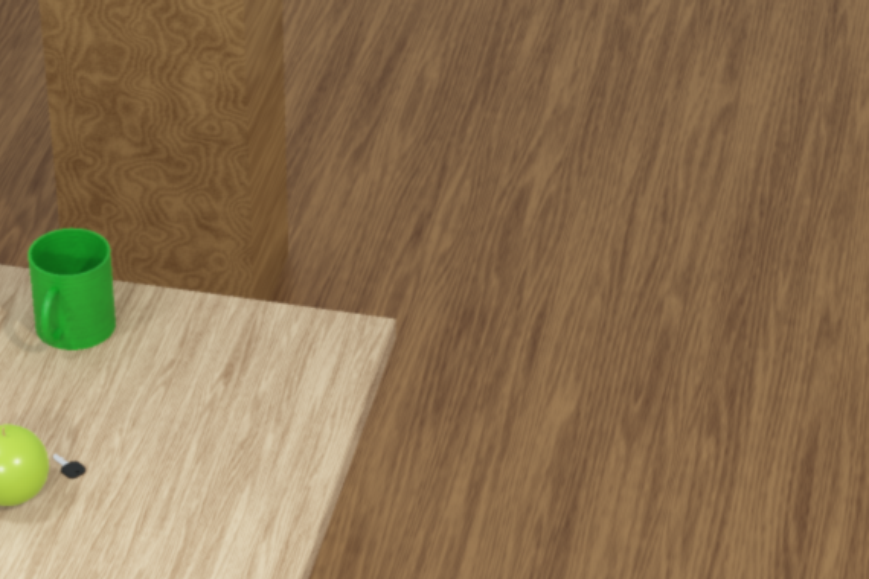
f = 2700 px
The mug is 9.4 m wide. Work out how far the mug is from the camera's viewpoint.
About 2.83 m
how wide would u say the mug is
Roughly 0.08 m. The 9.4 m figure must have the wrong number or unit.
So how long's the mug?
About 0.13 m
